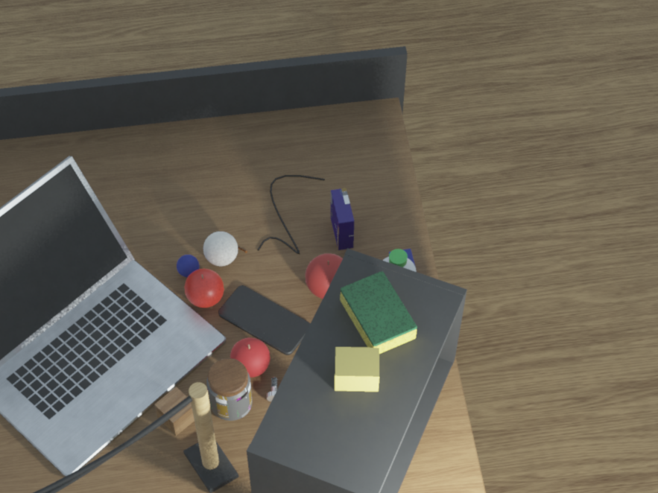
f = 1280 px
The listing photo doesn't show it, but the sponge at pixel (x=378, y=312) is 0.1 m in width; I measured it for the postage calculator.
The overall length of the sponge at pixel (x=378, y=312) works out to 0.15 m.
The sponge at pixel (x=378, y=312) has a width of 0.1 m.
